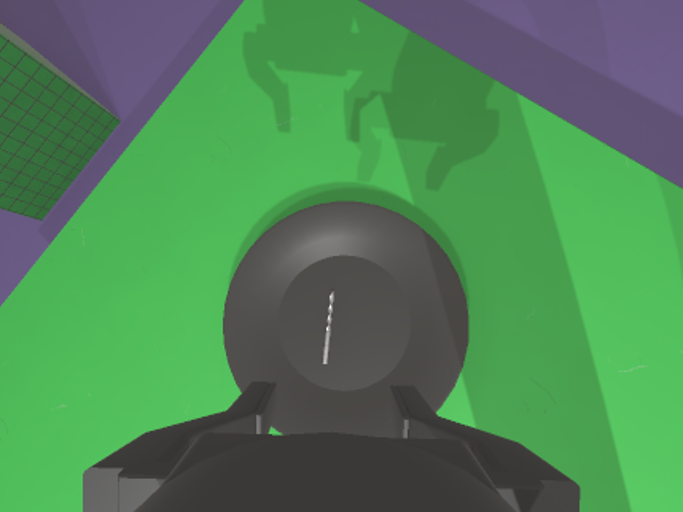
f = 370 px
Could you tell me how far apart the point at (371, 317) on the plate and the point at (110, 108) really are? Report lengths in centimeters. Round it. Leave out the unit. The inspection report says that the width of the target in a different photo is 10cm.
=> 173
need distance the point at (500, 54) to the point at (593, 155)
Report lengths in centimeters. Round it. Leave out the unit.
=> 122
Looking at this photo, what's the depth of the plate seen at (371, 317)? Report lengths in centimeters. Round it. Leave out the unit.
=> 33
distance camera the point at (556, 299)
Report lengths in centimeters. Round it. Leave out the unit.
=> 31
